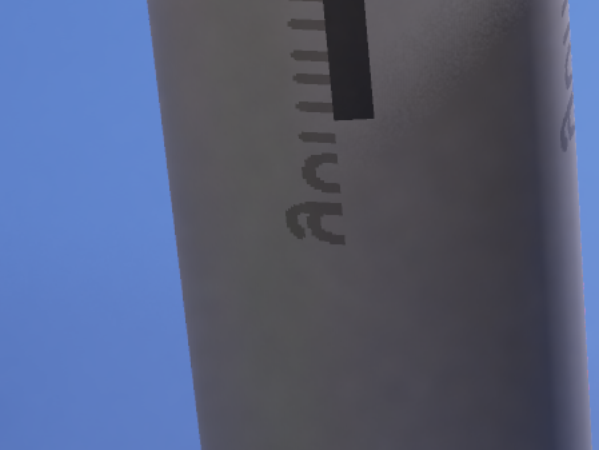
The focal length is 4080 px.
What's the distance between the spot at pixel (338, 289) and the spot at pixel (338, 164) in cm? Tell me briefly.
About 1.9 cm, straight-line.
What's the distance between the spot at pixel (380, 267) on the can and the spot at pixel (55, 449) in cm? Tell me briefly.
Somewhere around 13.8 cm.
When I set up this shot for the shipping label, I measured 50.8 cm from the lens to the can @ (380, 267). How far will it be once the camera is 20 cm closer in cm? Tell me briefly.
Going by the figure you gave, it's 30.8 cm.
